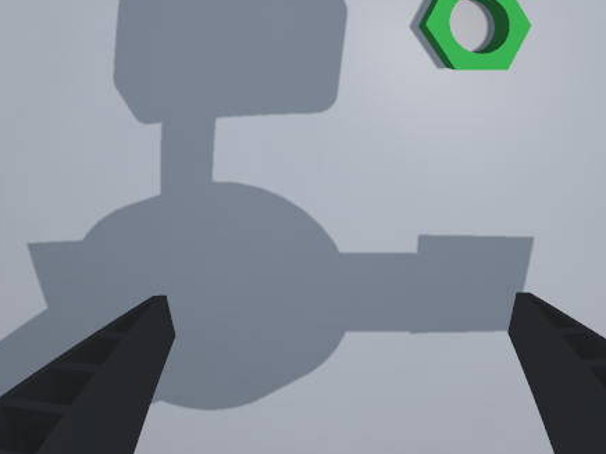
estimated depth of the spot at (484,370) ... 165 mm
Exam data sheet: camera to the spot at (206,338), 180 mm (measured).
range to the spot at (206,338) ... 180 mm
